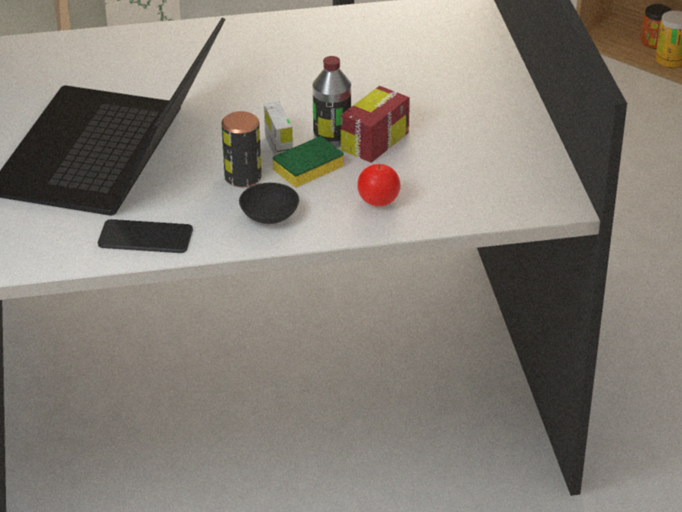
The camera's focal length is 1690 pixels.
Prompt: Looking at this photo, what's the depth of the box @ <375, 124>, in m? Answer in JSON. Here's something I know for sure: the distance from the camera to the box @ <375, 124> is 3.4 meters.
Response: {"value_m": 3.4}

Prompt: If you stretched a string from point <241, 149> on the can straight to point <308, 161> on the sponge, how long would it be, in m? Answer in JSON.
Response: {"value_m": 0.15}

